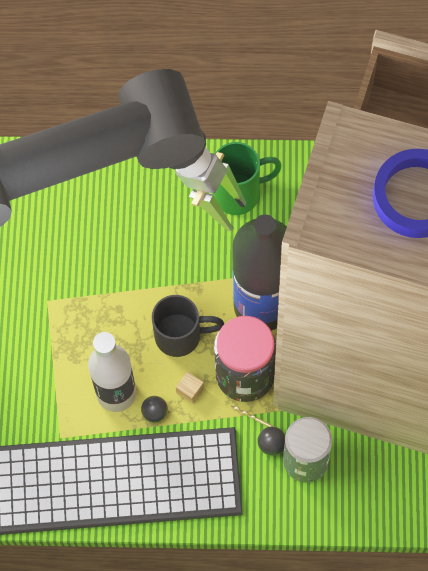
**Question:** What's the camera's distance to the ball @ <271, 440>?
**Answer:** About 2.4 m

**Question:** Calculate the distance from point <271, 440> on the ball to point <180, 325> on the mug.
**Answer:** About 0.24 m

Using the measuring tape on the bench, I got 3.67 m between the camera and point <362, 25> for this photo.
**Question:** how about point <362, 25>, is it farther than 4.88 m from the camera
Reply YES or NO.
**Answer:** NO

